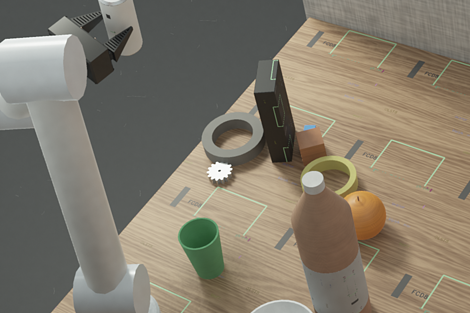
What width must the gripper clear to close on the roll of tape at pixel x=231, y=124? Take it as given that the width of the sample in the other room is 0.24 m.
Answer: 0.11 m.
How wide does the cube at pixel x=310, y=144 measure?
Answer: 0.04 m.
